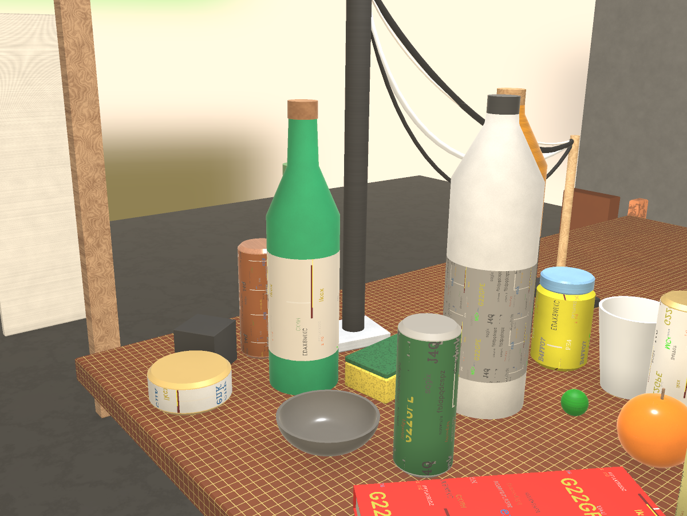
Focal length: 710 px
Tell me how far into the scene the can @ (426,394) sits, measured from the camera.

58.1 cm

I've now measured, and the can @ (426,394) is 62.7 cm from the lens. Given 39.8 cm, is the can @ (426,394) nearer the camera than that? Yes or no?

No

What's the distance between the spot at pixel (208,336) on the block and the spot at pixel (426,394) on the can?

30.9 cm

